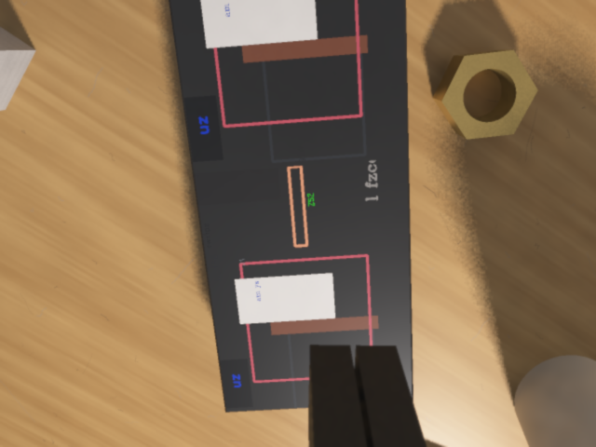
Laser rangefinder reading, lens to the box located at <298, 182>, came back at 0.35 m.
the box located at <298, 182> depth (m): 0.35
